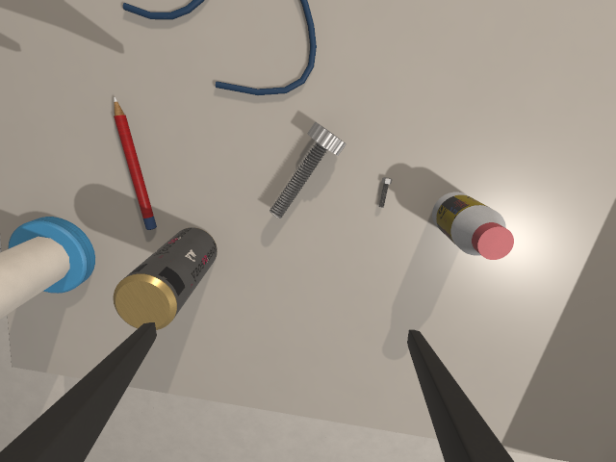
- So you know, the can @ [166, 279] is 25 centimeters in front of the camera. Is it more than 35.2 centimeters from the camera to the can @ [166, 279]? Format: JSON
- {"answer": false}
